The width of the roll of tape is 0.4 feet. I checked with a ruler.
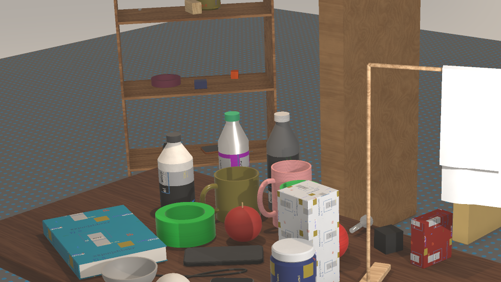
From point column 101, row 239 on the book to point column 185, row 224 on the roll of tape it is 0.6 feet.
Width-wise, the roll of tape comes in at 0.4 feet.
